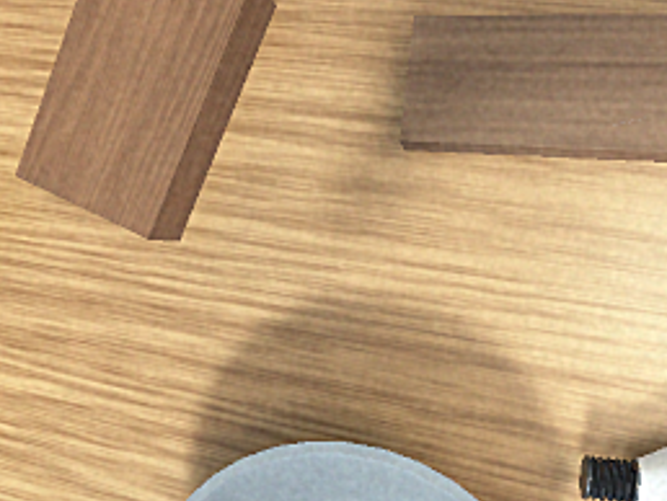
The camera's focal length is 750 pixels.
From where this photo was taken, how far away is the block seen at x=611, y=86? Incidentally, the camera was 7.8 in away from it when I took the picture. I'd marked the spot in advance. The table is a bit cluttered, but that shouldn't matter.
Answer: 7.8 in
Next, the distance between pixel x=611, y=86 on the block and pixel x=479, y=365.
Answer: 3.1 in
